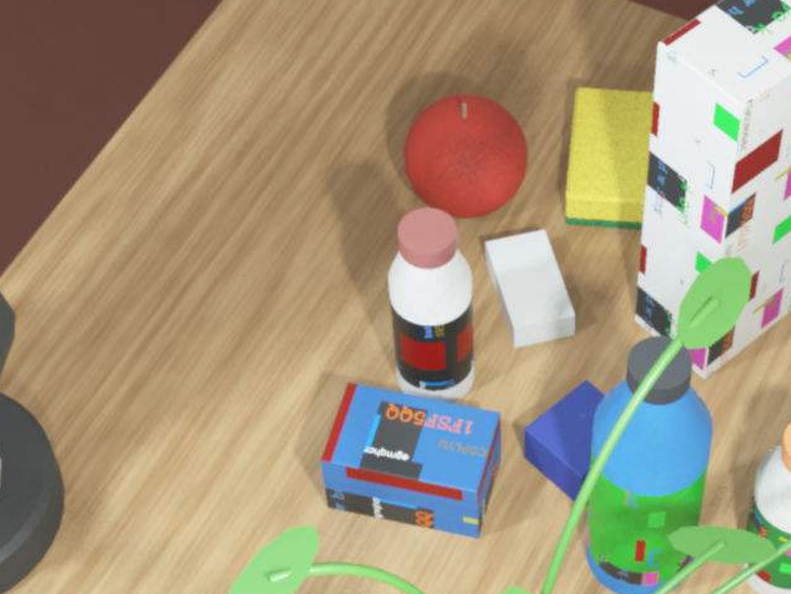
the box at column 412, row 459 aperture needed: 90 mm.
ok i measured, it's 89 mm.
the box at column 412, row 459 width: 89 mm.
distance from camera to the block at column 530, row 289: 1098 mm.
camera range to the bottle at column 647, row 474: 910 mm.
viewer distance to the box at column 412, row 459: 997 mm.
